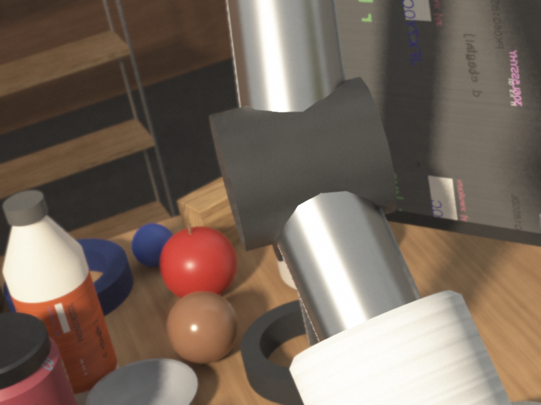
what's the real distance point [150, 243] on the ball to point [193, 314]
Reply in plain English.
The straight-line distance between point [150, 243] on the ball and point [193, 314] is 16.5 centimetres.
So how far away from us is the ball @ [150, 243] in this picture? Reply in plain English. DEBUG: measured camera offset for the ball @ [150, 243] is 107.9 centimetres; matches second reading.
Along the camera's viewing axis, the ball @ [150, 243] is 107.9 centimetres out.
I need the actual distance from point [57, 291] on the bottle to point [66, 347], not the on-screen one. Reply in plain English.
Straight-line distance, point [57, 291] on the bottle to point [66, 347]: 5 centimetres.
